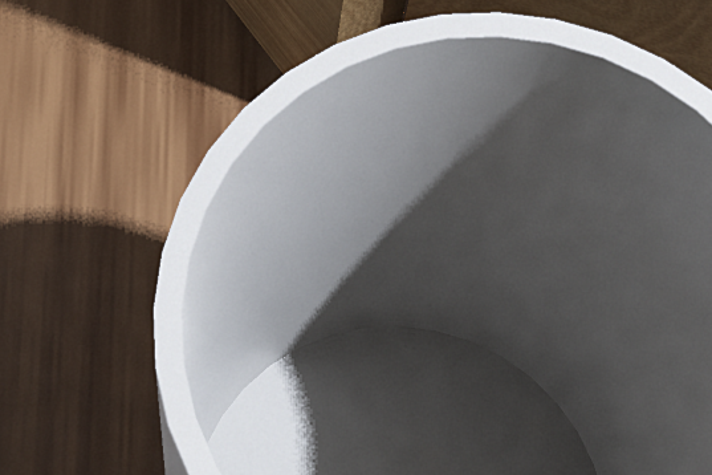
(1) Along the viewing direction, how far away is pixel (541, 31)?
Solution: 210 millimetres
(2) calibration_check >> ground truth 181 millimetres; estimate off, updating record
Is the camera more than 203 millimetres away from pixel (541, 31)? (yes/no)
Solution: no
